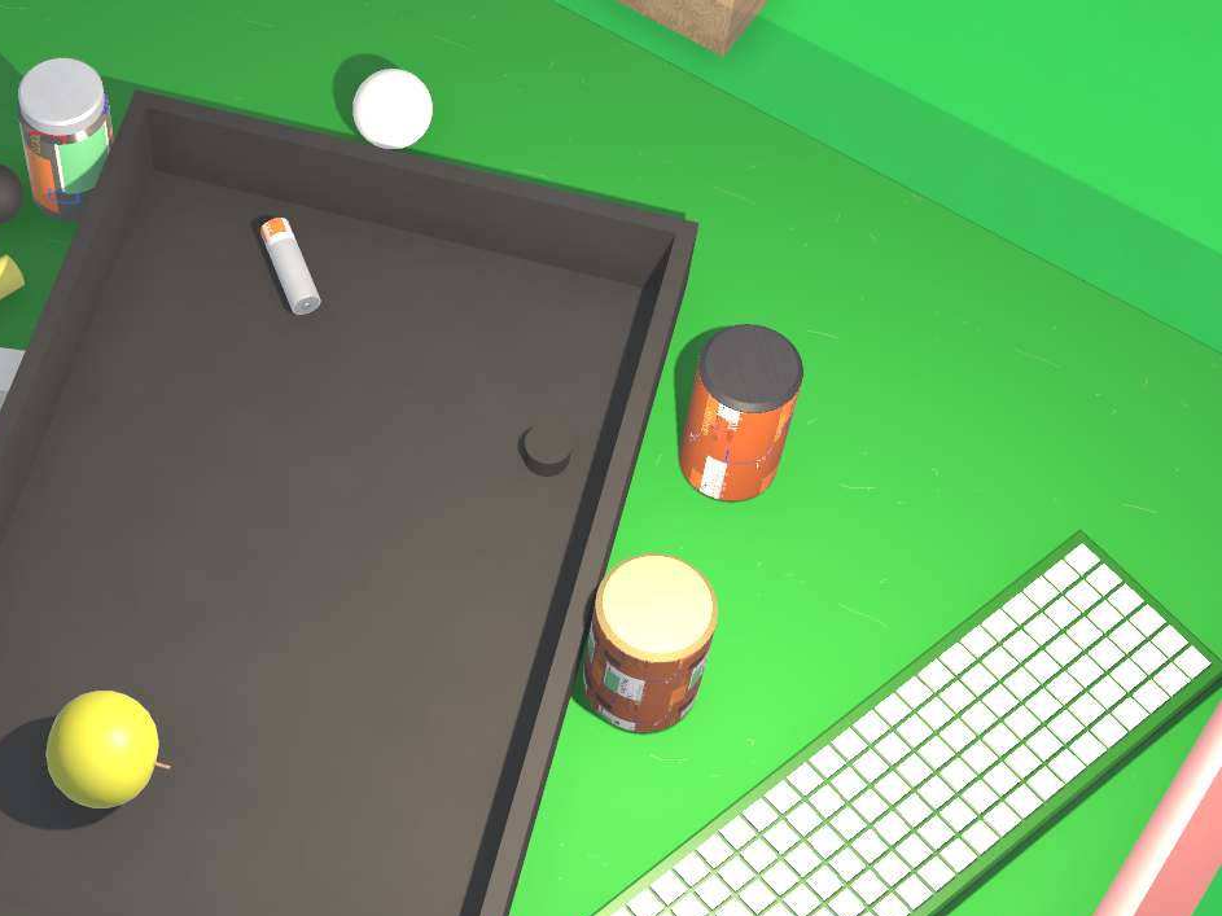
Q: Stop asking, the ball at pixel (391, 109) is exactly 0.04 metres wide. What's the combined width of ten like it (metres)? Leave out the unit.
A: 0.4
